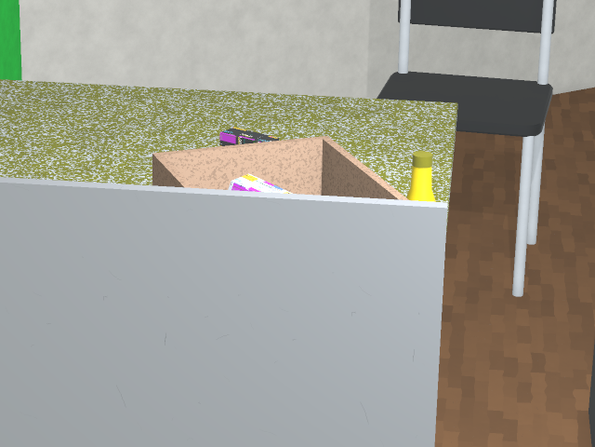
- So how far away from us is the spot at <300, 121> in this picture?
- 3.5 meters, roughly.
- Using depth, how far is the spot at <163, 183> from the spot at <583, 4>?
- Looks like 3.71 meters.
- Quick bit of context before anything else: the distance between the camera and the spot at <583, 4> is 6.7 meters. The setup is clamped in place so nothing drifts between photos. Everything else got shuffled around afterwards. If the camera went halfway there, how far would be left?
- Going by the figure you gave, it's 3.35 meters.
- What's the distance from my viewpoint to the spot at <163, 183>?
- 2.96 meters from the camera.
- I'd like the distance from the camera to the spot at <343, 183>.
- The camera is 3.03 meters from the spot at <343, 183>.
